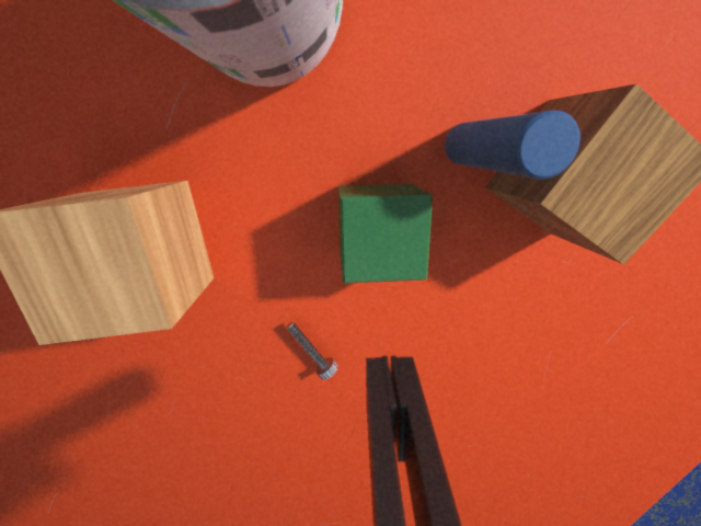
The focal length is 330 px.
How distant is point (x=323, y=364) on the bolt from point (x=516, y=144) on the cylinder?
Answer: roughly 164 millimetres
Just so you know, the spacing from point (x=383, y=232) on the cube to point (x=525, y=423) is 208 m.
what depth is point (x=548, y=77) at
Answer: roughly 173 millimetres
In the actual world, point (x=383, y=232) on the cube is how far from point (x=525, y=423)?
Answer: I think there's been a mix-up: it looks like 208 millimetres, not 208 m.
